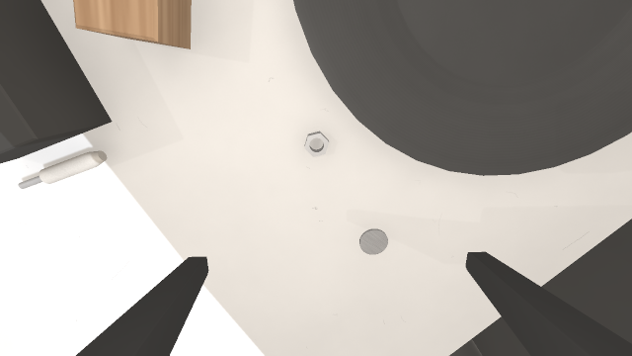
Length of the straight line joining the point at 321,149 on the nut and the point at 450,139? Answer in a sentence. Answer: I'd say 74 millimetres.
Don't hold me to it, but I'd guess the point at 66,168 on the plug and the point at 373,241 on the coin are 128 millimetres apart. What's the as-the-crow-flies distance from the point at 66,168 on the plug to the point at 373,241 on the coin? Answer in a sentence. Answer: The distance is about 191 millimetres.
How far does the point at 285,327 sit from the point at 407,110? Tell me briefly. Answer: Somewhere around 178 millimetres.
